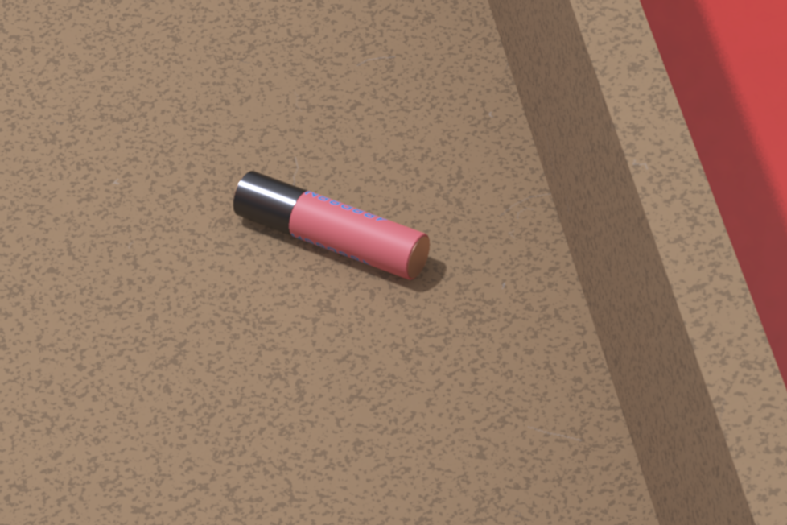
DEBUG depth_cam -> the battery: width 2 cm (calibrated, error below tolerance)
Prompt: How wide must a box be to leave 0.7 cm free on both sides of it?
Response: 3.4 cm

